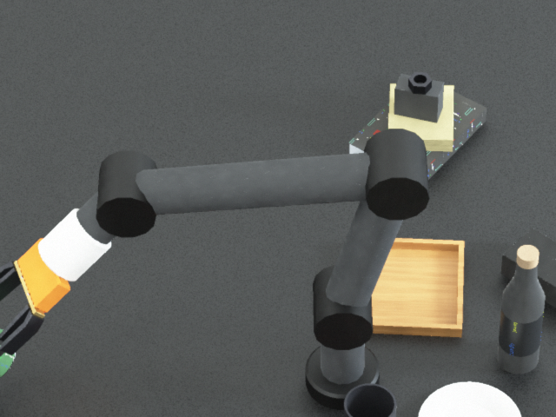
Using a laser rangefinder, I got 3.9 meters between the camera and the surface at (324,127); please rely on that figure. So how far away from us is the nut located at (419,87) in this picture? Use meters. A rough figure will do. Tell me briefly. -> That's 3.8 meters.
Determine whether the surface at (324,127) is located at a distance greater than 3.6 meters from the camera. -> Yes
